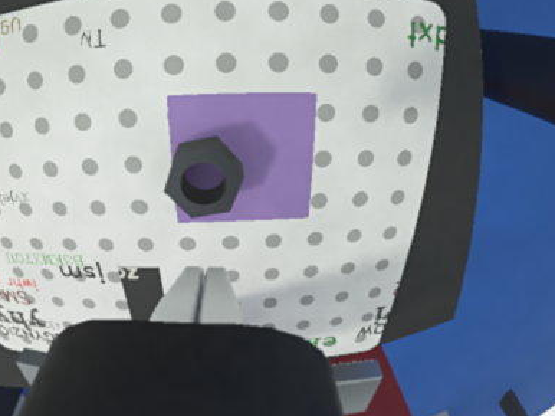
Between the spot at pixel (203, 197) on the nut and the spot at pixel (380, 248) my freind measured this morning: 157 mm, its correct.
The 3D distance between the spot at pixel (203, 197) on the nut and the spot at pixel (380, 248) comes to 157 mm.
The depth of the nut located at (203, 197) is 226 mm.
